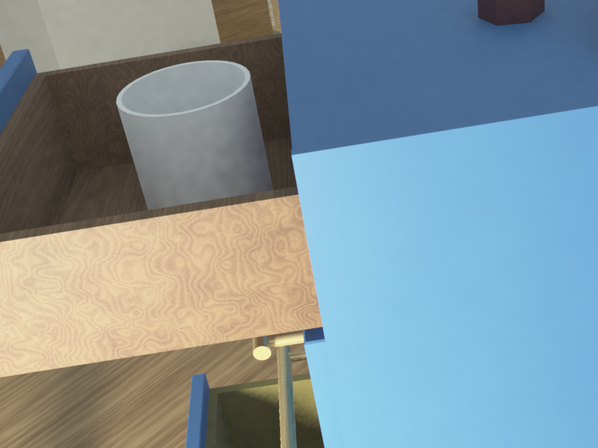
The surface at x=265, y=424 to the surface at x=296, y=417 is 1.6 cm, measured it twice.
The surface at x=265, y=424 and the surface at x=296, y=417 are 1.6 cm apart.
